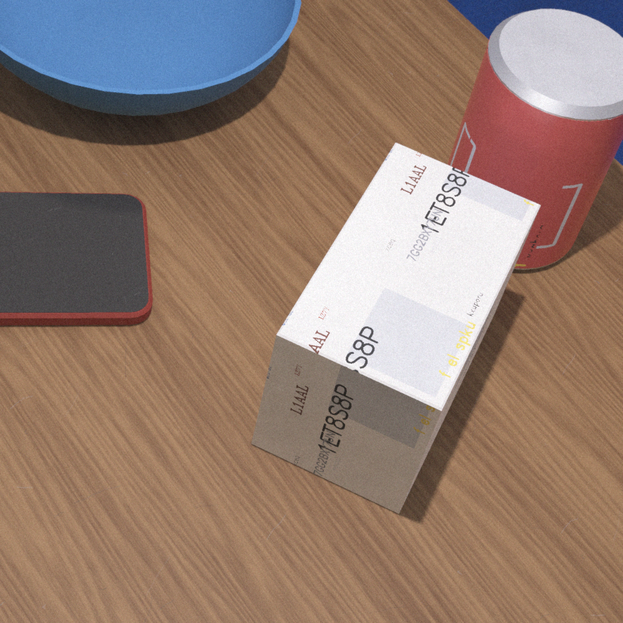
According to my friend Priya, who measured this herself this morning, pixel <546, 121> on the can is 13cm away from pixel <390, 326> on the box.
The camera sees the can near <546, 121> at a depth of 60cm.
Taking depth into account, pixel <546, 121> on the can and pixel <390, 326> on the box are 13cm apart.
